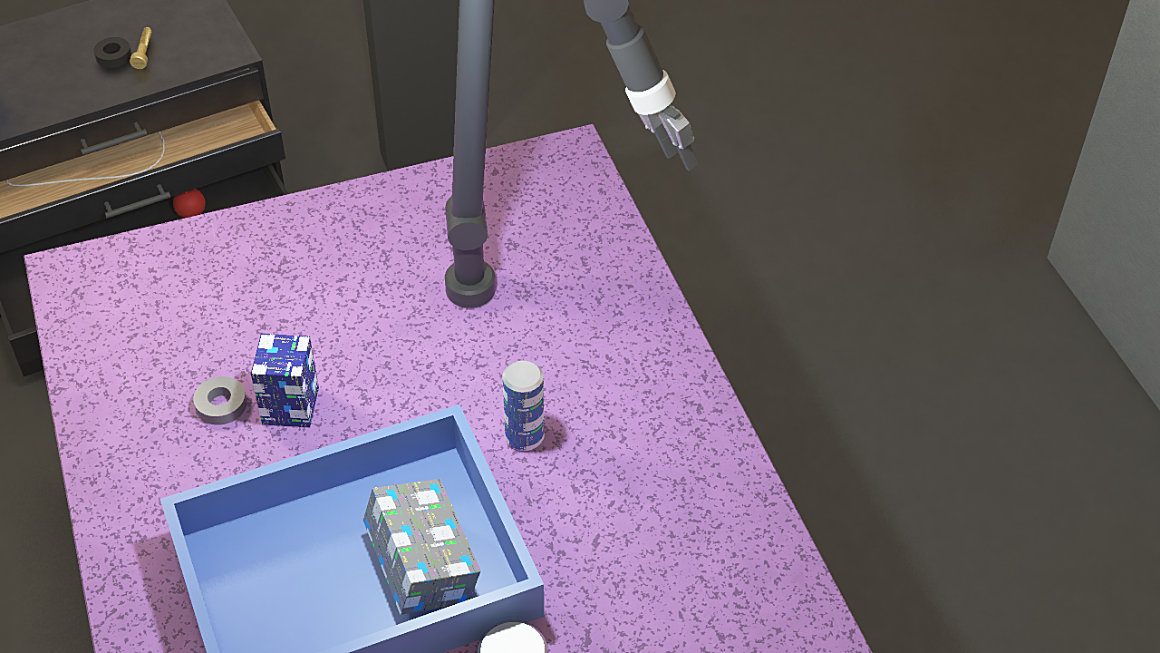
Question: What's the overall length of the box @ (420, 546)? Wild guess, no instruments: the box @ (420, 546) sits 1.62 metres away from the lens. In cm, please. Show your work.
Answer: Depth: about 204.8 cm
Edges: (397, 484), (446, 606)
Apparent span = sqrt((446 - 397)^2 + (606 - 484)^2) = 131 px
Focal length: about 1640 px
Actual span = depth * apparent span / focal length = 204.8 * 131 / 1640 = 16.4 cm
